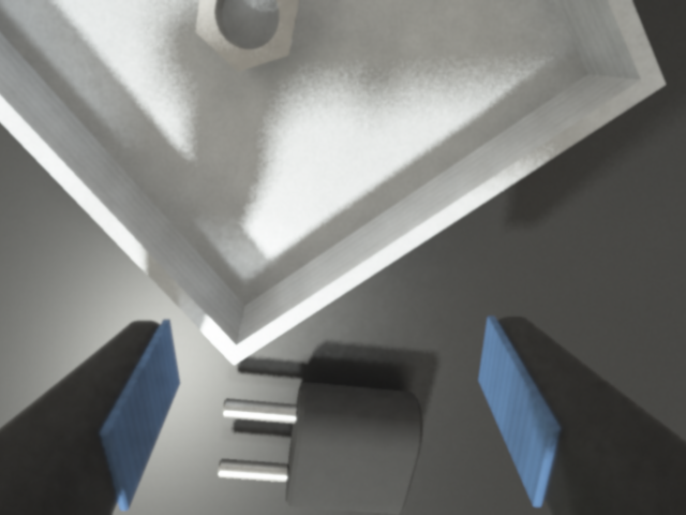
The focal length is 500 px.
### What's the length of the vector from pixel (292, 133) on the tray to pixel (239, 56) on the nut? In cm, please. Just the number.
1.9

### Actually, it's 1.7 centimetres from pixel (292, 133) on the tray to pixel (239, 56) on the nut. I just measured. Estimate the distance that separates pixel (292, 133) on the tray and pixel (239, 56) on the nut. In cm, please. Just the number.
1.7

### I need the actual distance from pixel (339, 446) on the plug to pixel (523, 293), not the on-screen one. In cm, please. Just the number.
5.1

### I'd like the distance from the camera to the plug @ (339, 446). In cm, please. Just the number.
10.2

